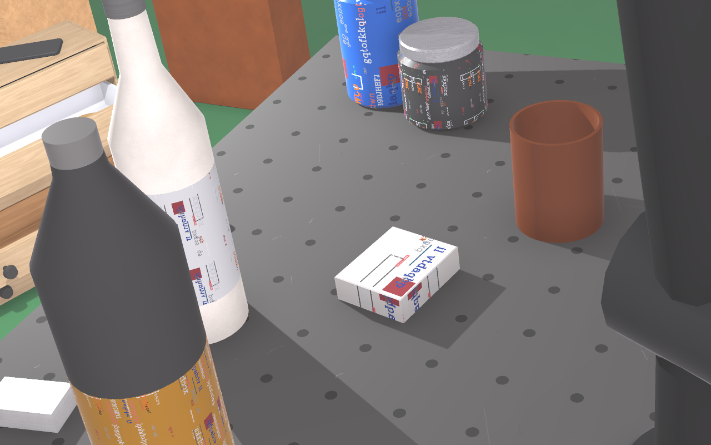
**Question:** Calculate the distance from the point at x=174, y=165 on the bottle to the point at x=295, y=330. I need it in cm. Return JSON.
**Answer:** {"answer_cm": 18.3}

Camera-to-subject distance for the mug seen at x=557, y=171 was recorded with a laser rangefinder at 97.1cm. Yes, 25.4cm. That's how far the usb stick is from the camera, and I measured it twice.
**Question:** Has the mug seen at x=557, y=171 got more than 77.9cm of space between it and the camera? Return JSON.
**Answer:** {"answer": true}

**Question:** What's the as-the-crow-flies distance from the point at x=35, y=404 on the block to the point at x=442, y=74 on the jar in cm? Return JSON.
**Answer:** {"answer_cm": 51.7}

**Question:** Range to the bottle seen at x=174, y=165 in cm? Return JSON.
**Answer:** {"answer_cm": 86.5}

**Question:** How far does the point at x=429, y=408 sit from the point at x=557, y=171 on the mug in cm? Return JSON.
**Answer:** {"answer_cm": 24.2}

